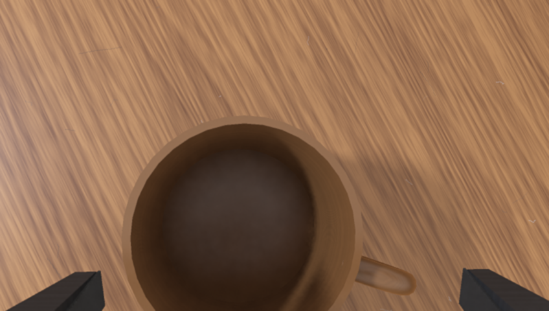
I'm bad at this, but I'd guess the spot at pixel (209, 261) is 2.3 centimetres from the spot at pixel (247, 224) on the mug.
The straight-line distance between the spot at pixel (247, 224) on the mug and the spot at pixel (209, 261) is 2.7 centimetres.
